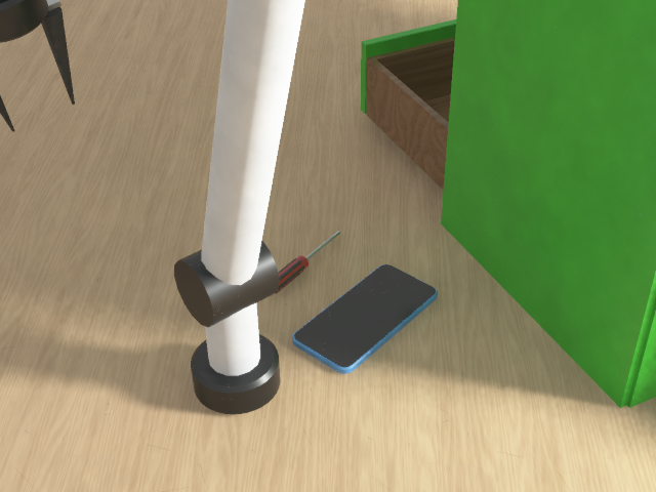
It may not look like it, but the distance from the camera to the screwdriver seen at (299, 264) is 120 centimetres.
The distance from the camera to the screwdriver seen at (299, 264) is 120 centimetres.
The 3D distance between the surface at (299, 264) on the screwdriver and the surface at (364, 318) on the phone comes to 12.1 centimetres.
